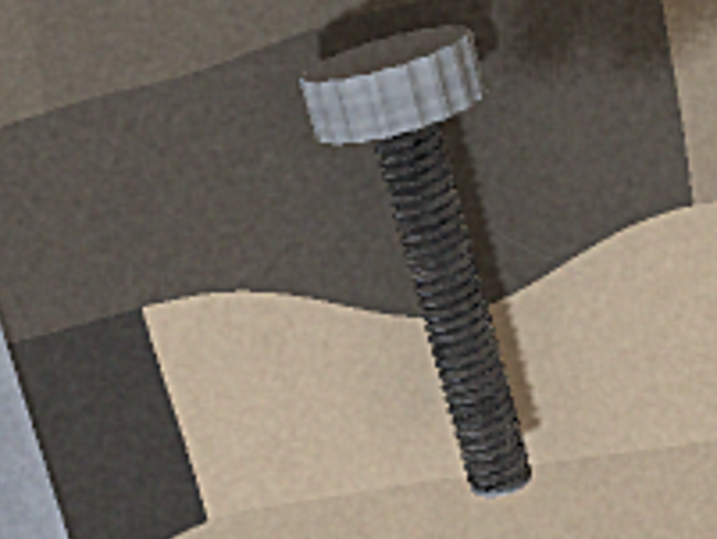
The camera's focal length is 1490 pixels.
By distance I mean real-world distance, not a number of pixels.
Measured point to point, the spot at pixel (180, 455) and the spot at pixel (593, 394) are 3 inches apart.
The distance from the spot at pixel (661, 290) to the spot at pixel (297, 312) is 2 inches.
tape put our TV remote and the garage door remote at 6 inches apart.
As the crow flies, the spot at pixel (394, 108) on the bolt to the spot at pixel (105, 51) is 2 inches.
